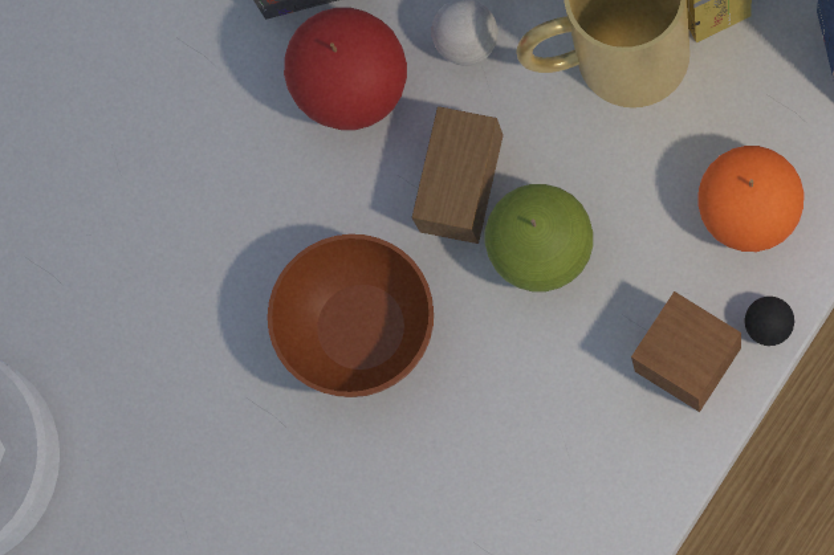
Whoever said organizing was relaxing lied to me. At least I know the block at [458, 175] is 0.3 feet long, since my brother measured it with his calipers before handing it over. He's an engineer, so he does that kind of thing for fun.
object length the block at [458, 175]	0.3 feet
